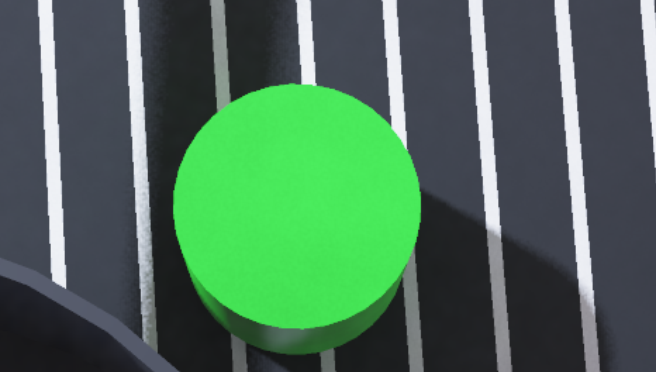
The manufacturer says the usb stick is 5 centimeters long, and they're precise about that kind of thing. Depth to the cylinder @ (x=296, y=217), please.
About 46 centimeters.

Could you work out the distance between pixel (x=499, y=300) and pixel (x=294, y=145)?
Roughly 8 centimeters in a straight line.

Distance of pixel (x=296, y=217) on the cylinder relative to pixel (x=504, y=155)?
About 8 centimeters, straight-line.

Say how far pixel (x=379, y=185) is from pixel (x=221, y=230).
The distance is about 3 centimeters.

